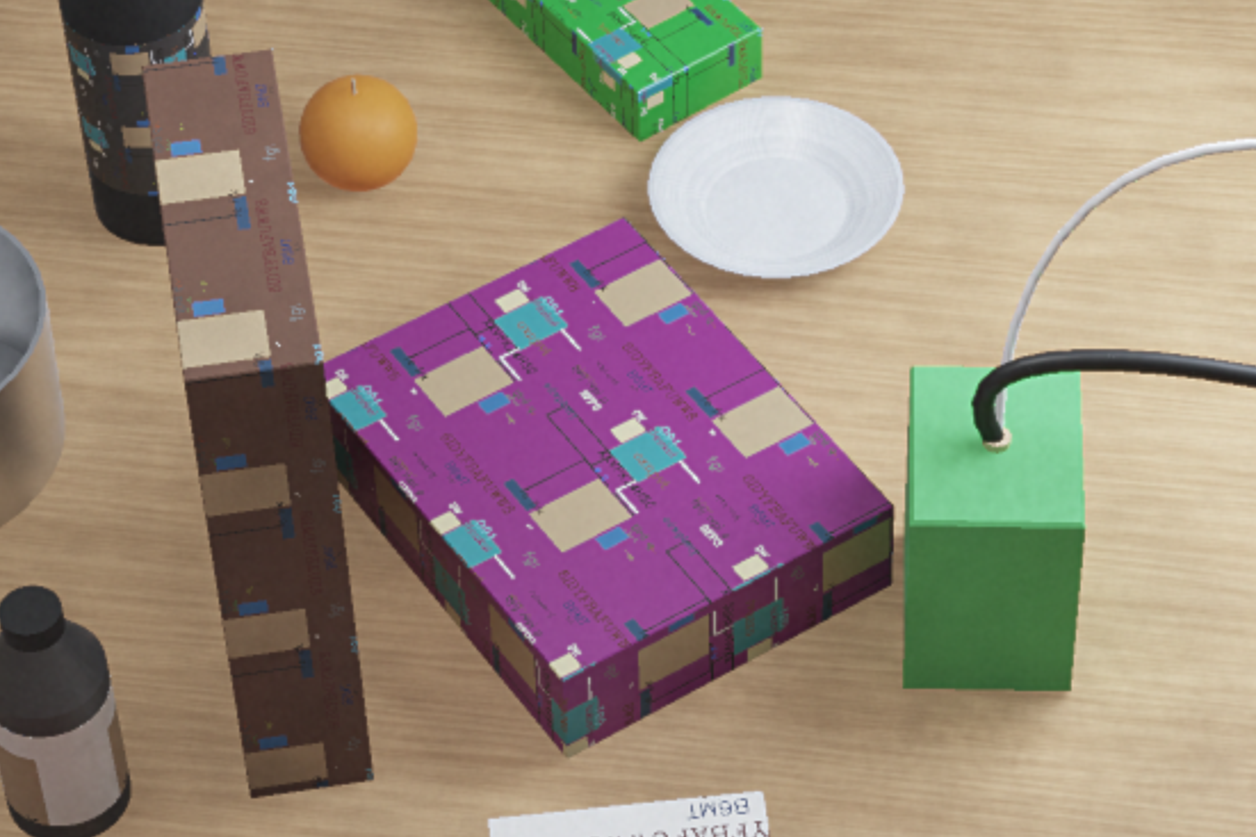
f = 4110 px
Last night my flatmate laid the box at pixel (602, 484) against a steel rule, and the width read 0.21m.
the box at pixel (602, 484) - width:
0.21m
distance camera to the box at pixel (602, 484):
2.1m
